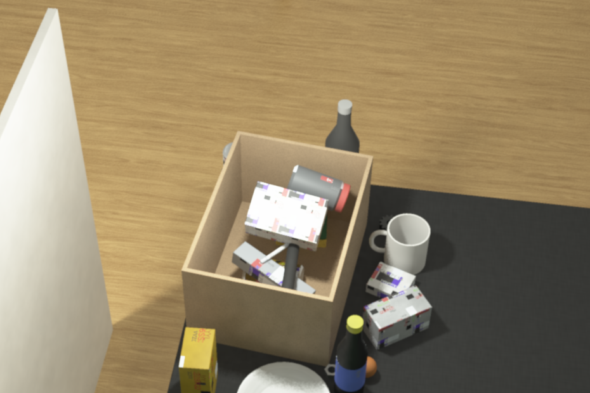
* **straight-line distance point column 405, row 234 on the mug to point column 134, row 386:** 1m
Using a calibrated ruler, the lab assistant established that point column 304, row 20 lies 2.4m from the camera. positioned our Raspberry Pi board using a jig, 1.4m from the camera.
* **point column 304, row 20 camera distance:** 2.4m
